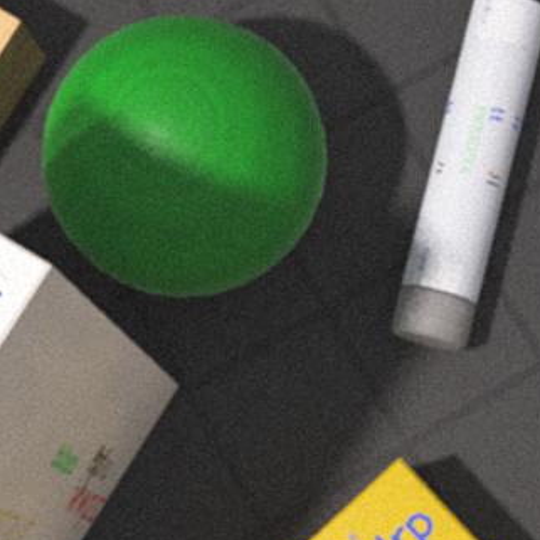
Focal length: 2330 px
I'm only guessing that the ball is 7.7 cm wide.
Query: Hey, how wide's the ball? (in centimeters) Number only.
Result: 6.5
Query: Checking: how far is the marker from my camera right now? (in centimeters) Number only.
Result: 56.7
